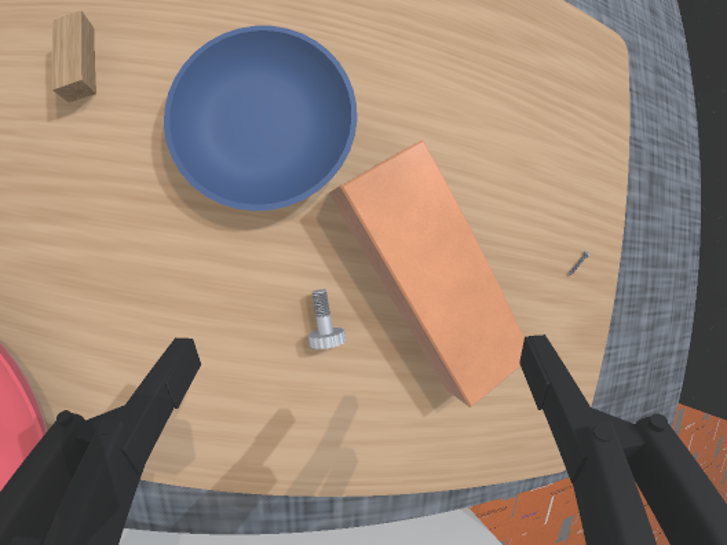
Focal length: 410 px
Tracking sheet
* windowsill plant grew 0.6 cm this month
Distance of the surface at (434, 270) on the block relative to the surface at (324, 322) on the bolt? about 6.1 cm
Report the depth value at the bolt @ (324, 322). about 20.7 cm
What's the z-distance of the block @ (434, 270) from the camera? about 20 cm
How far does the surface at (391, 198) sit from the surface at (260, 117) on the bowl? about 8.1 cm
